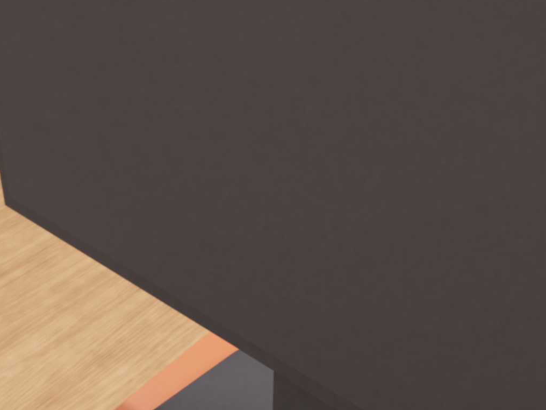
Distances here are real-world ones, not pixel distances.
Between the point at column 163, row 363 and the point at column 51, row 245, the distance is 0.492 meters.
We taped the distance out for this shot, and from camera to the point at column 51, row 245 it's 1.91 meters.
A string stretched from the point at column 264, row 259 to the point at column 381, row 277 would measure 0.074 meters.
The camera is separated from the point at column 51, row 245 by 1.91 meters.
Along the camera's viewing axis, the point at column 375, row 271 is 0.377 meters out.
